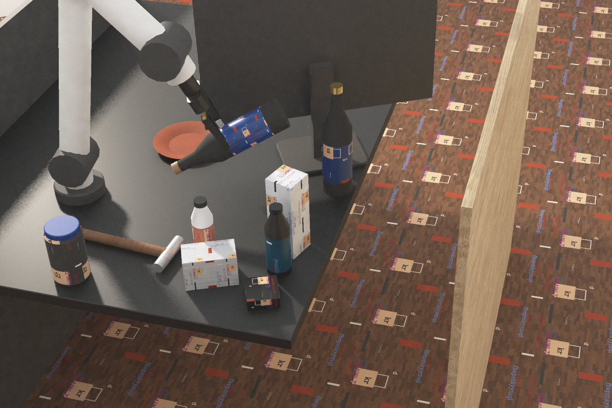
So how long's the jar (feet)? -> The true length of the jar, not its pixel size, is 0.5 feet.
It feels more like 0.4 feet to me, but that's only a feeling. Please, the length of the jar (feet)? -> The span of the jar along its longest direction is 0.5 feet.
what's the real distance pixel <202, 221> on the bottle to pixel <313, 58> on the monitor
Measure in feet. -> As the crow flies, pixel <202, 221> on the bottle to pixel <313, 58> on the monitor is 1.7 feet.
